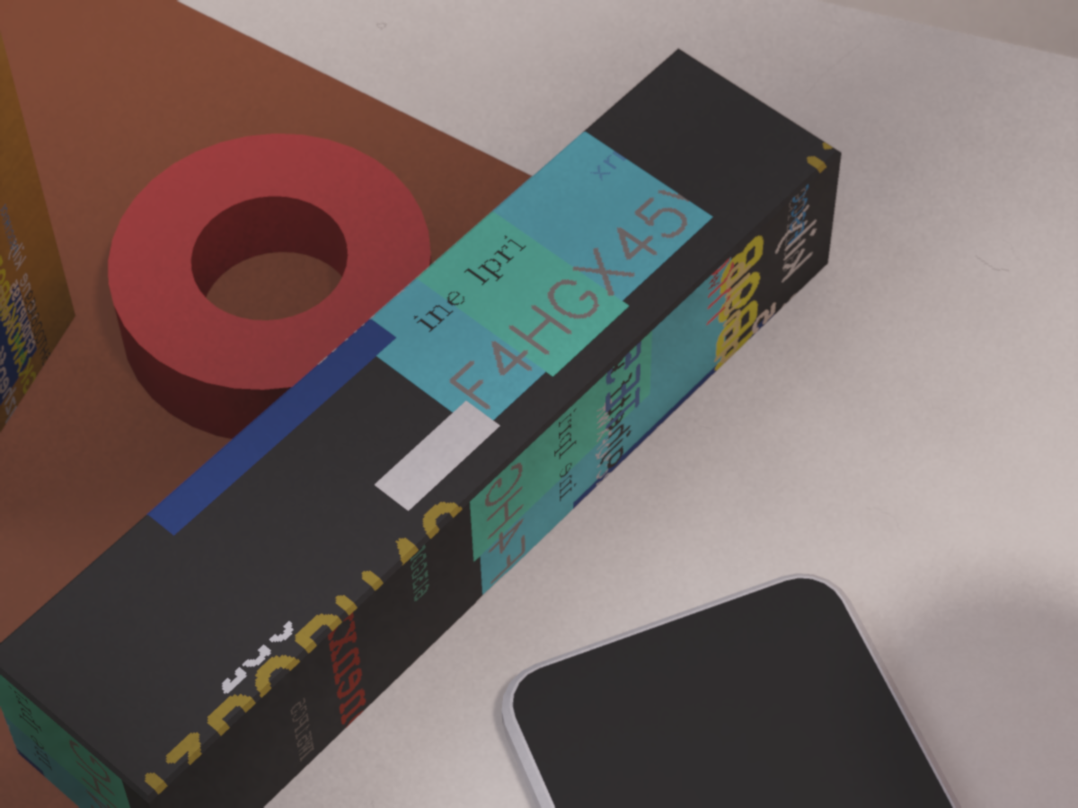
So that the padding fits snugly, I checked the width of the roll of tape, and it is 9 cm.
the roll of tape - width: 9 cm.
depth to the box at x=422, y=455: 67 cm.
